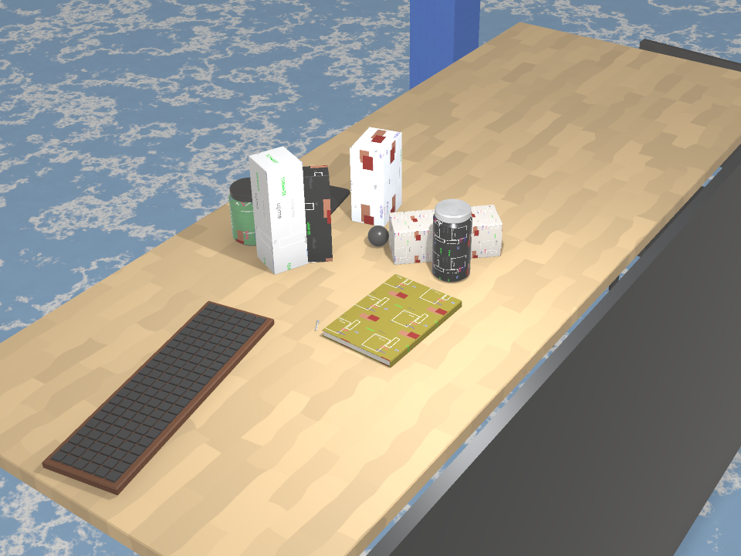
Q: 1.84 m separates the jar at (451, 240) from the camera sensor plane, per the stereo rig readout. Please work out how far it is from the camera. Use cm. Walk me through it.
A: Depth = 184.0 cm (from the question)
Answer: 184.0 cm
